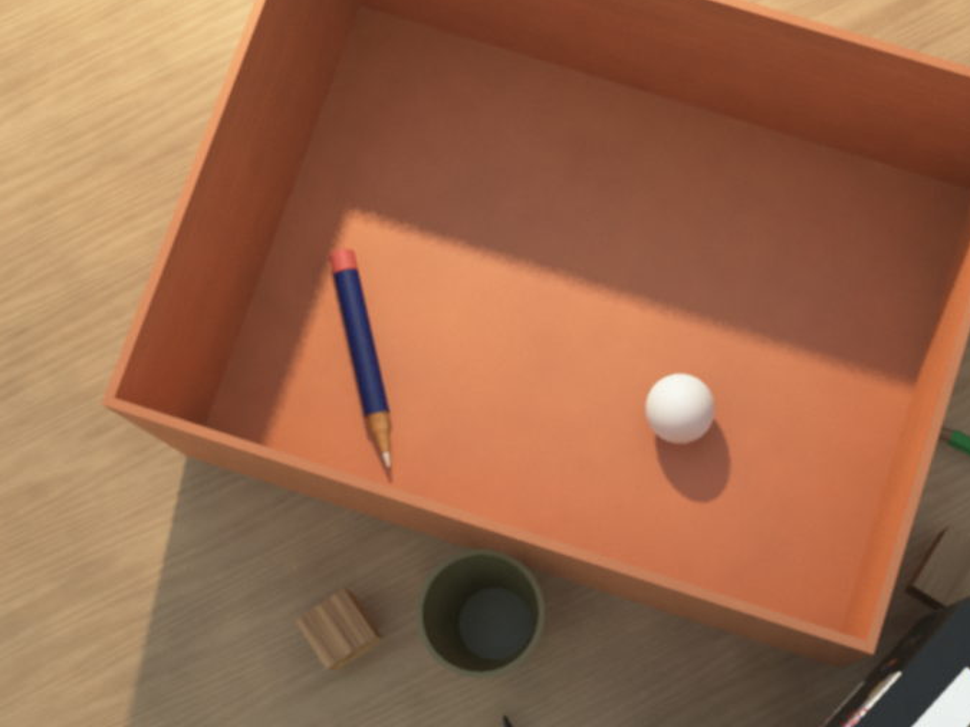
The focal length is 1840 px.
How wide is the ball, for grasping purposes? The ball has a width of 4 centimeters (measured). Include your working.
True size = 4.0 cm (your figure)
Answer: 4.0 cm
